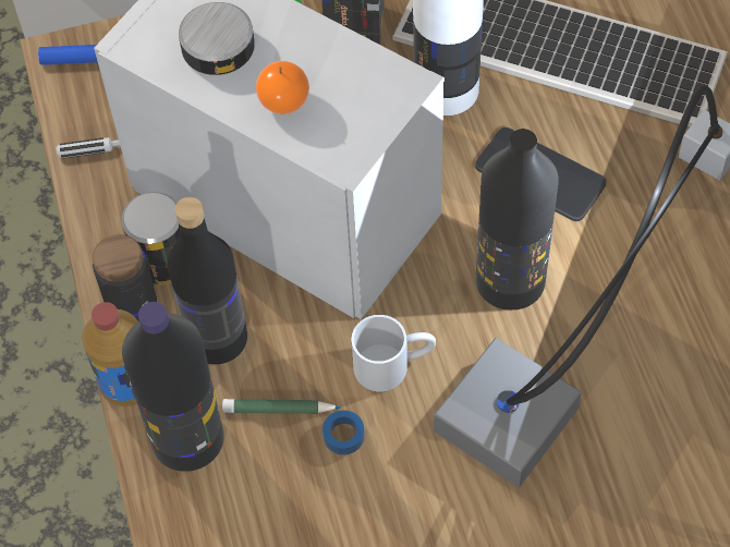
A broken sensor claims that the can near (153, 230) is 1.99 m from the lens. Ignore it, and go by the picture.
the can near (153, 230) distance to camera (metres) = 2.07
